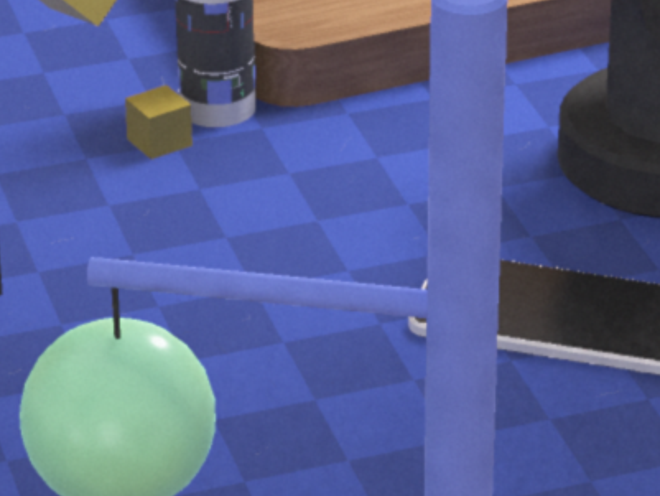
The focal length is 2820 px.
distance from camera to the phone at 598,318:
146 centimetres
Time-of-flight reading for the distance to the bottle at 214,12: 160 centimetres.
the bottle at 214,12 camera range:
160 centimetres
